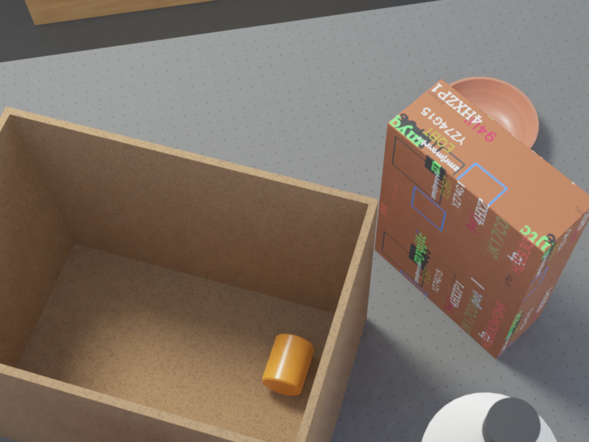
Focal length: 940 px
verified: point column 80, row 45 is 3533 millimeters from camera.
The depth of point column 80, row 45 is 3533 millimeters.
